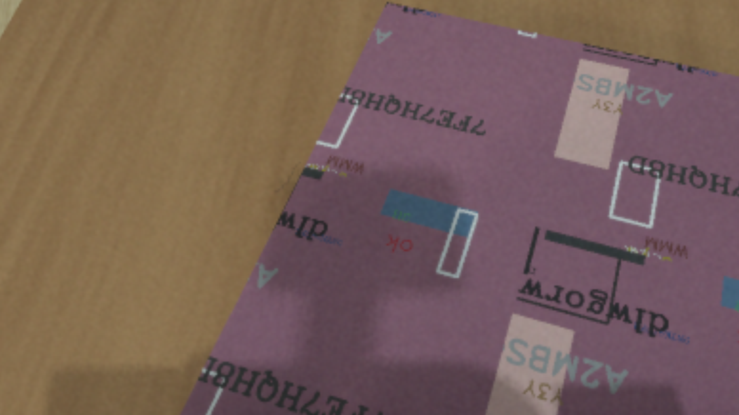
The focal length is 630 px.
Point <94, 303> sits 0.16 metres from the camera.
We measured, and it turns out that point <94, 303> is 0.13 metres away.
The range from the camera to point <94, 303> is 0.13 metres.
